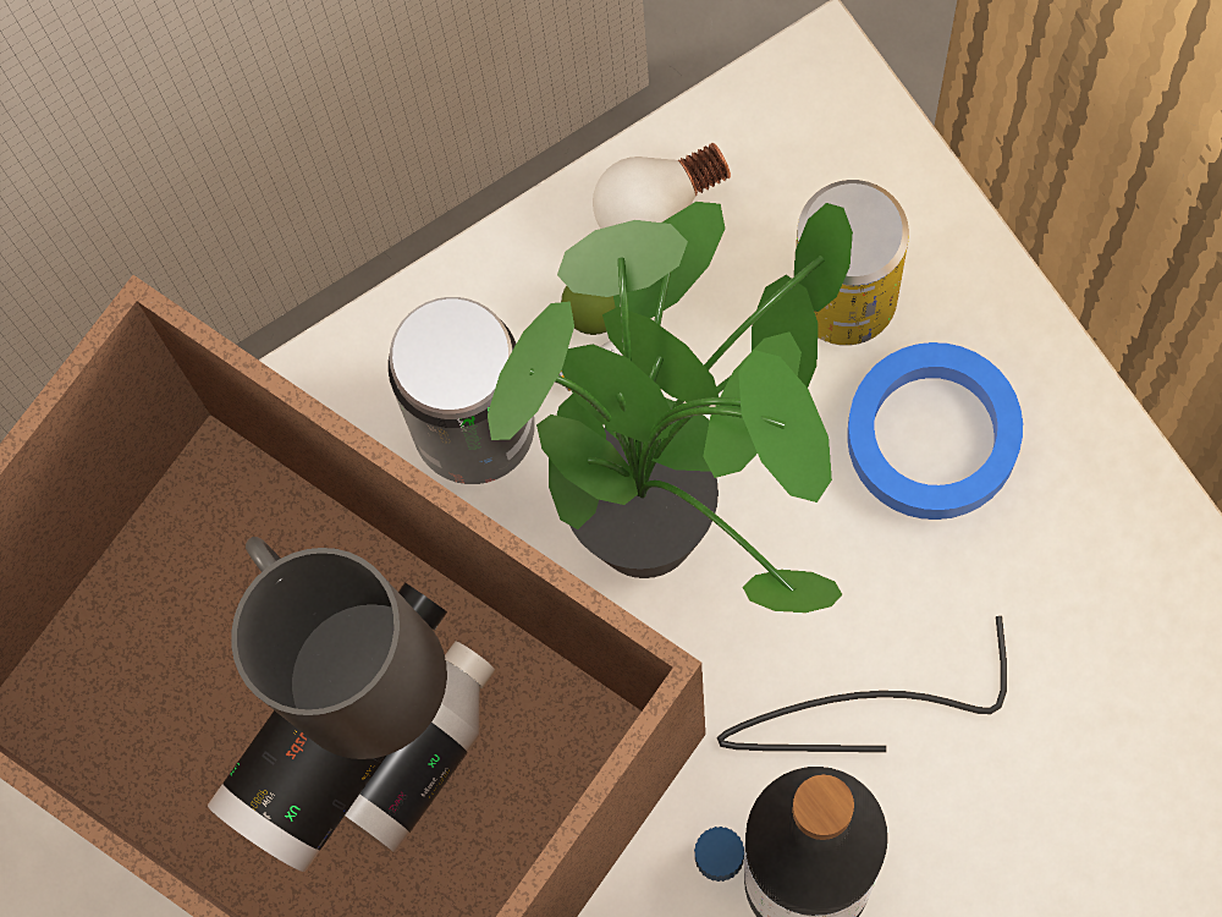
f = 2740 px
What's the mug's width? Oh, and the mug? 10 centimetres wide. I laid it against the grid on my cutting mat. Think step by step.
True size ≈ 10.0 cm (from the question)
So the width is 10.0 cm.
